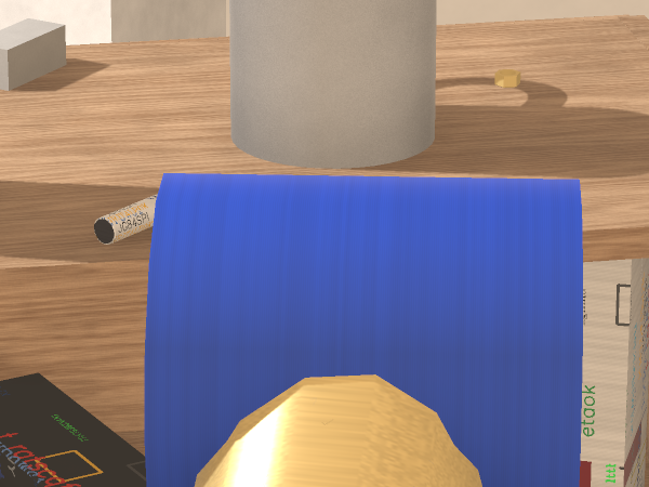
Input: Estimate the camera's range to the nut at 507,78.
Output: ~139 cm
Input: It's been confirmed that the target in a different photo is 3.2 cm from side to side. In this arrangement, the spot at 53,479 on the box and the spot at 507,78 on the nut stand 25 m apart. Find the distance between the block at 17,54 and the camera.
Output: ~138.9 cm
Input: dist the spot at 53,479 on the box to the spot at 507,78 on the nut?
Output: About 25.4 cm, going by the photo. Is 25 m a typo?
